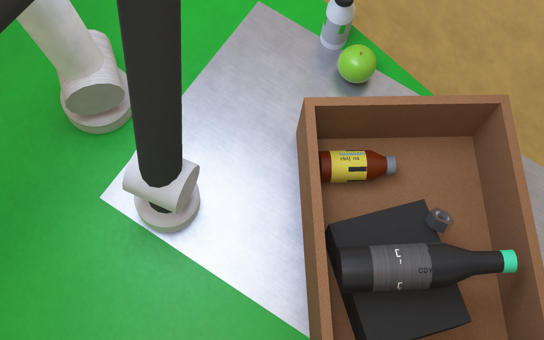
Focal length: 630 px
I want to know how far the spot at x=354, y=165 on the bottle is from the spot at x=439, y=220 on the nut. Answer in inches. 5.9
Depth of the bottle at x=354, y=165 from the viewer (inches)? 37.2
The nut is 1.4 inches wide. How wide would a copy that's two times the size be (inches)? 2.8
